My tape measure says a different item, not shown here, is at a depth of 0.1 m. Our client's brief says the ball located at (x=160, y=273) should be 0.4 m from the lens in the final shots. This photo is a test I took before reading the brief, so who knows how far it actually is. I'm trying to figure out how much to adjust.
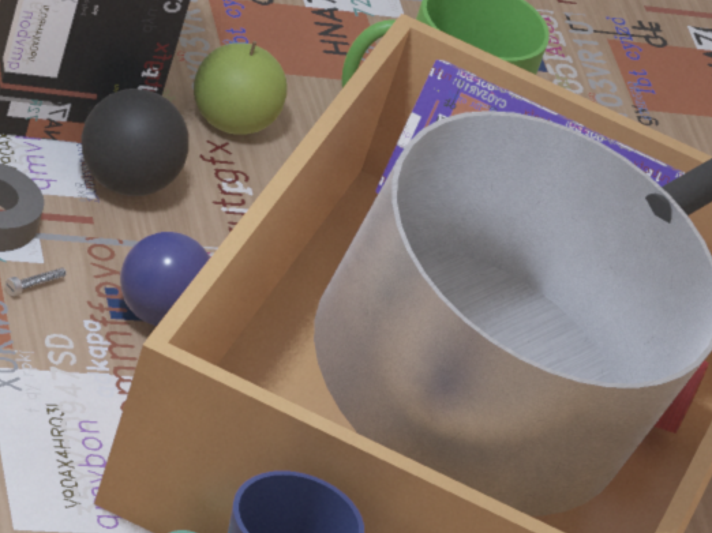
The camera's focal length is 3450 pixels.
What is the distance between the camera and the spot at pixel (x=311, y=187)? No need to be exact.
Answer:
Depth: 2.1 m.
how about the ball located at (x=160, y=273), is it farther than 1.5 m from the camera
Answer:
Yes.
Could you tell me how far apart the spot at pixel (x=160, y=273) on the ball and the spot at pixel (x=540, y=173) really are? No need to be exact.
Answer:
Estimated: 0.2 m.
